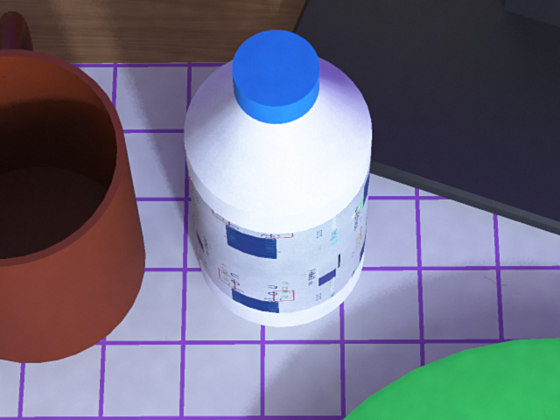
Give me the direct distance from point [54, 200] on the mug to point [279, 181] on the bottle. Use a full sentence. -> The straight-line distance between point [54, 200] on the mug and point [279, 181] on the bottle is 15.6 centimeters.
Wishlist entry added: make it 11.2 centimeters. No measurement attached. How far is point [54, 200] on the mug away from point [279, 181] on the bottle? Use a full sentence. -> In the real scene, point [54, 200] on the mug and point [279, 181] on the bottle are separated by 15.6 centimeters, point to point.
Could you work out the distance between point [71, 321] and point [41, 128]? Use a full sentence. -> The direct distance between point [71, 321] and point [41, 128] works out to 8.3 centimeters.
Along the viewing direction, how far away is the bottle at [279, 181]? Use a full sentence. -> Seen from the camera, the bottle at [279, 181] lies at a depth of 68 centimeters.
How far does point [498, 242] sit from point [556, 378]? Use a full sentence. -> Measured in 3D, the distance from point [556, 378] to point [498, 242] is 7 centimeters.
